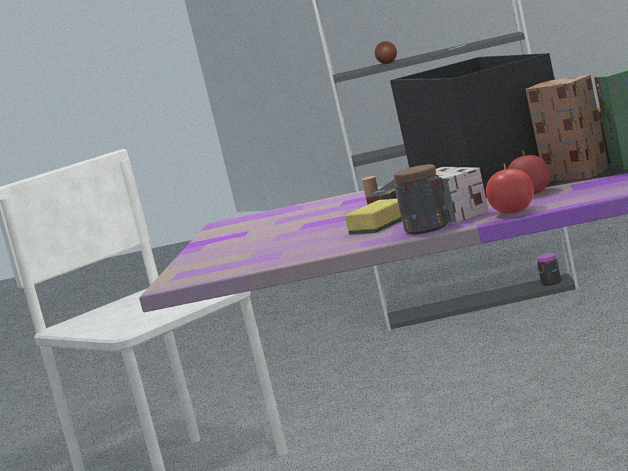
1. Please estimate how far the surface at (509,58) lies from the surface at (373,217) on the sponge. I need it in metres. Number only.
0.49
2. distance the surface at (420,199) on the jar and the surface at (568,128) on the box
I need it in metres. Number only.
0.33
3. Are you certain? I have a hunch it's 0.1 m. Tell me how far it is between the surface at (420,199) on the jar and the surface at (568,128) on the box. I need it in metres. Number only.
0.33
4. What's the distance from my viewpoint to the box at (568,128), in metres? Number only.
2.41
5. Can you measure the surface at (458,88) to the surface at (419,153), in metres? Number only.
0.26
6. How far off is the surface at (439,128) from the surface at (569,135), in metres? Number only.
0.26
